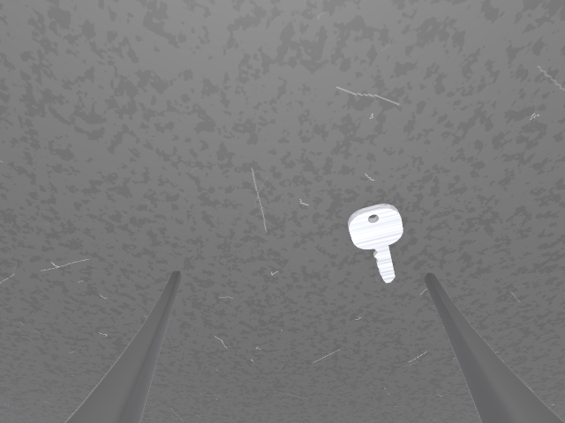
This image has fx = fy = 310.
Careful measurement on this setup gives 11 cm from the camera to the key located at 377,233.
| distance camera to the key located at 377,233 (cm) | 11 |
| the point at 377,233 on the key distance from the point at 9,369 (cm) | 23 |
